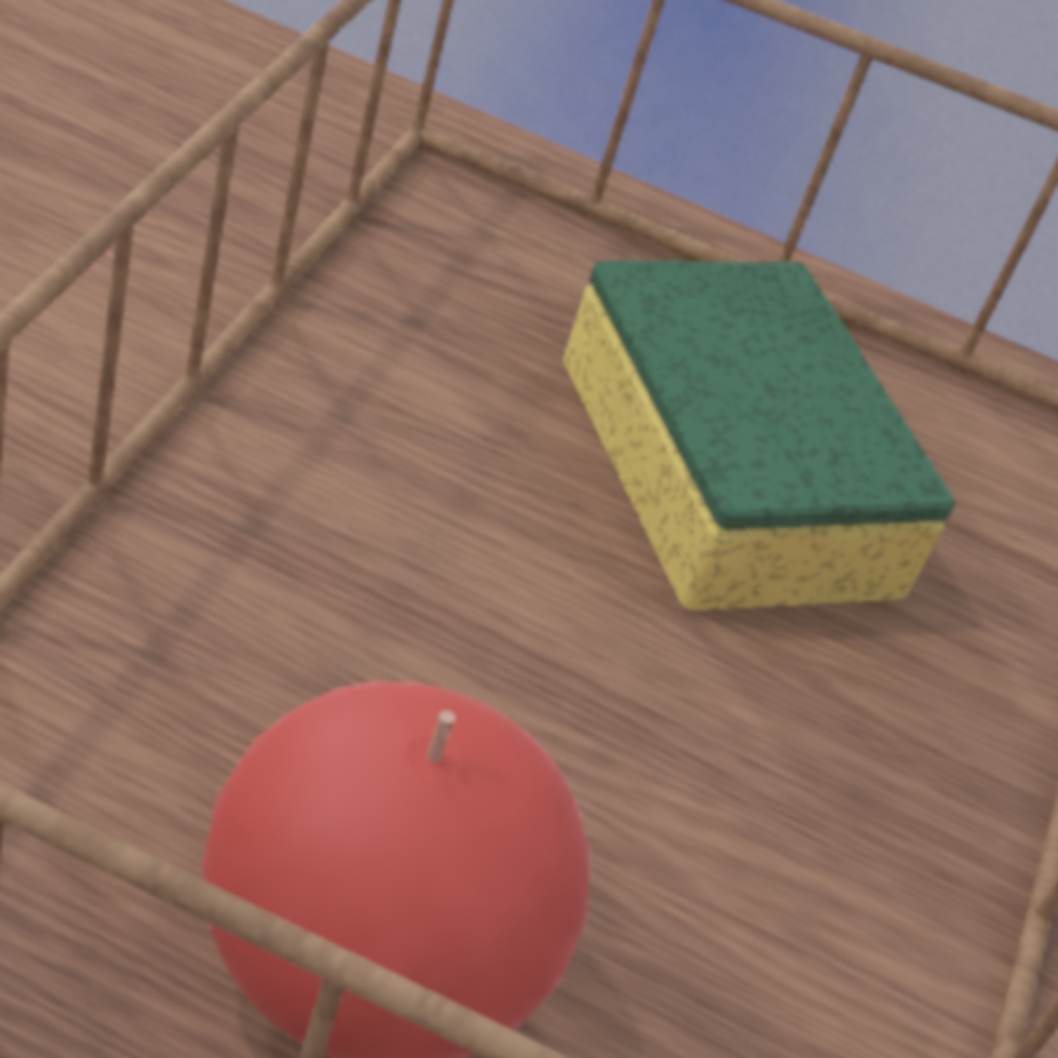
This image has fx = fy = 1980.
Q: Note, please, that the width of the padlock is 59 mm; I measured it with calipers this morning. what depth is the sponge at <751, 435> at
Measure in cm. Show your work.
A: Real size ~ 6.5 cm
Opposite edges: (628, 489), (870, 371)
Size in the image = sqrt((870 - 628)**2 + (489 - 371)**2) = 269 px
Distance = focal length * real size / size in the image = 1980 * 6.5 / 269 = 47.8 cm
